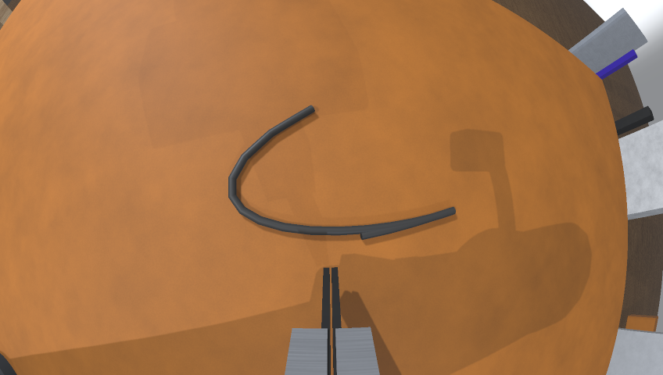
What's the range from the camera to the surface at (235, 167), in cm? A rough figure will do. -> 16 cm
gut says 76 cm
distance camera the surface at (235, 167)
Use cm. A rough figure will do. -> 16 cm
